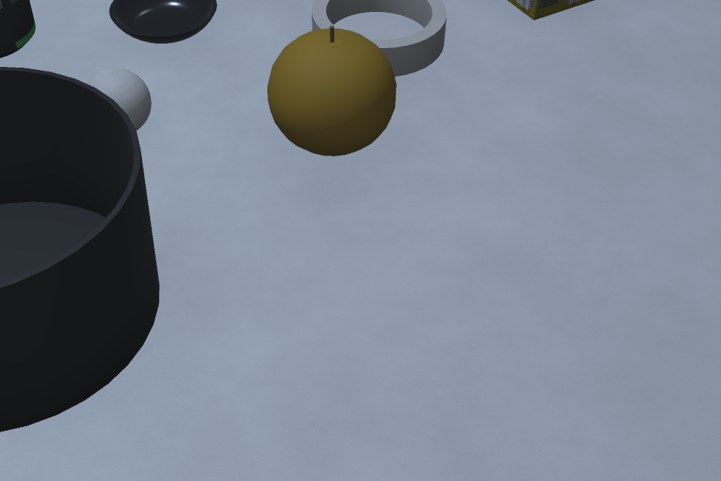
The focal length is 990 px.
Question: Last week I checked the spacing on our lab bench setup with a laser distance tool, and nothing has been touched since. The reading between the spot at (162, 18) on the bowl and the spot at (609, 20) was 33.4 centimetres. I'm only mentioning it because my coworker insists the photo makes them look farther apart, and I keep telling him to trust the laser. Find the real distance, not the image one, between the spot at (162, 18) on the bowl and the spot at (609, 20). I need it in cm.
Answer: 33.4

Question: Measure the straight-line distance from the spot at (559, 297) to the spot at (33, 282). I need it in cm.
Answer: 27.6

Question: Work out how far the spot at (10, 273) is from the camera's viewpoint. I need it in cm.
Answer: 54.2

